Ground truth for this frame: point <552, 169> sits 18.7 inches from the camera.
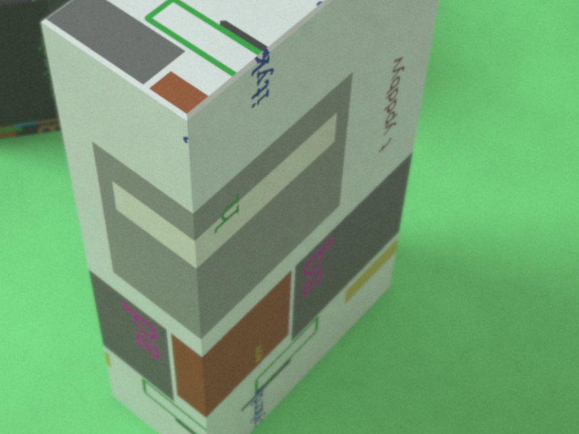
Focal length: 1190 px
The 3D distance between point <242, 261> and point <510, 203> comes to 7.1 inches.
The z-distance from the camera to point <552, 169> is 18.7 inches.
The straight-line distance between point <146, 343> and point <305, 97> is 4 inches.
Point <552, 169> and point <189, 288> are 8.5 inches apart.
